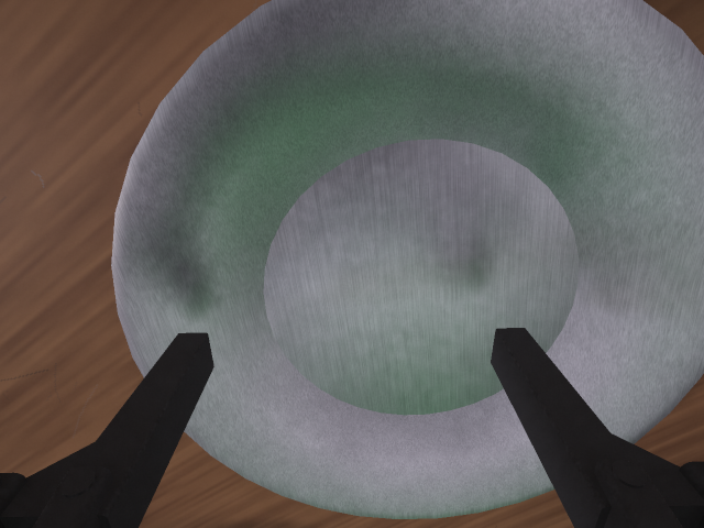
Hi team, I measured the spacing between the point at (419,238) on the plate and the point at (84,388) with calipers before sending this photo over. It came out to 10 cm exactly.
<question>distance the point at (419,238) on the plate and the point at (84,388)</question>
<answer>Straight line: 10 cm.</answer>
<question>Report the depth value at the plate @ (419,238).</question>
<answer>It's 9 cm away.</answer>
